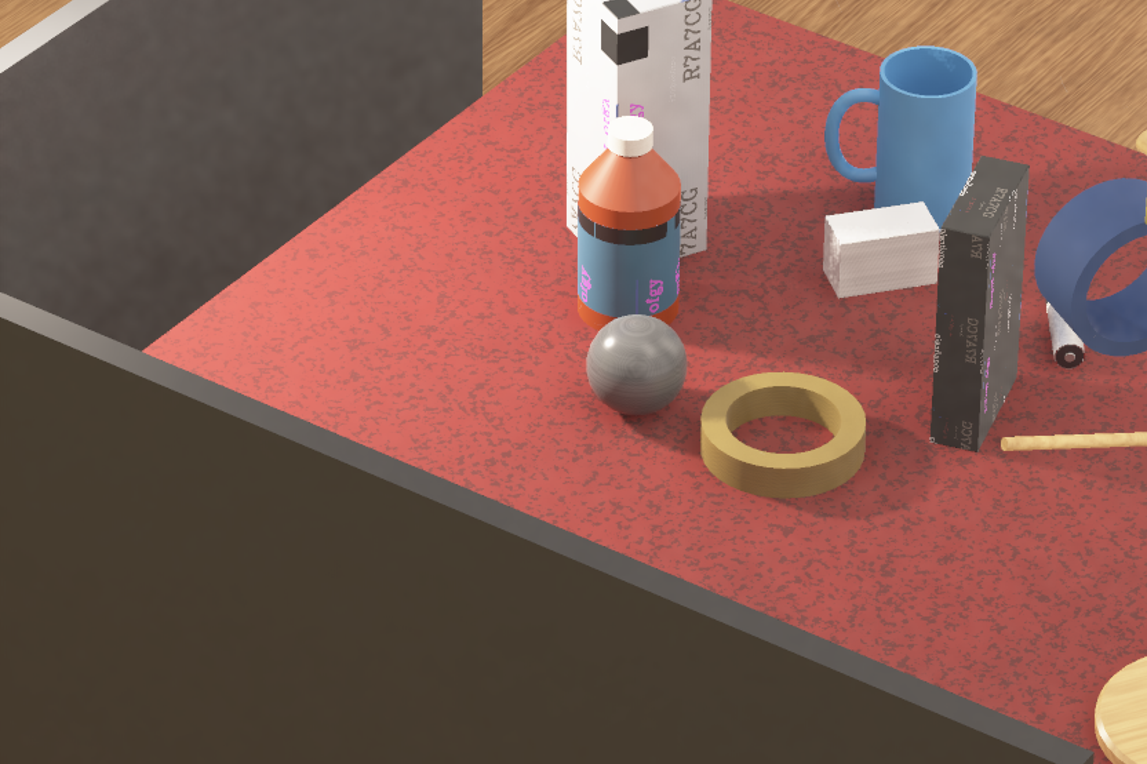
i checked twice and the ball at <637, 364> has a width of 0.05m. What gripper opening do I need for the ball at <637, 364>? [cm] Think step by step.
Real span ≈ 5.0 cm, as given
There's nothing to calculate: the width is 5.0 cm.
